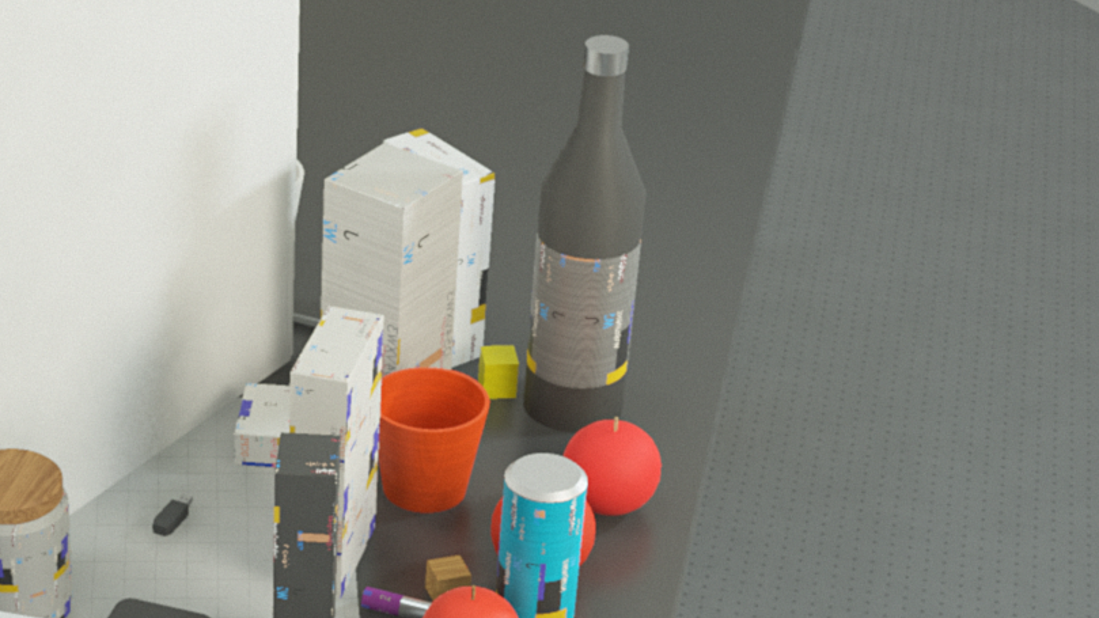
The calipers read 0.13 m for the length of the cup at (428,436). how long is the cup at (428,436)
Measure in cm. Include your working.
Physical span ≈ 13.0 cm (your figure)
So the length is 13.0 cm.
